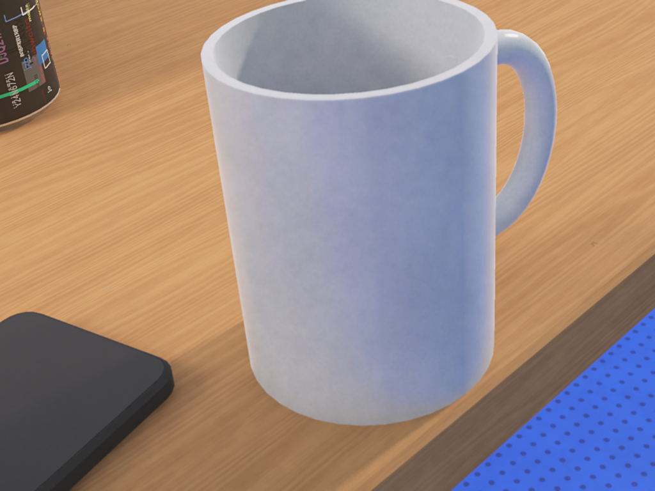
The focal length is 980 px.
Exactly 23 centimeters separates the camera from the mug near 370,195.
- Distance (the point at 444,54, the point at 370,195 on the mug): 6 centimeters
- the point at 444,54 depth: 27 centimeters
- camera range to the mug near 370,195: 23 centimeters
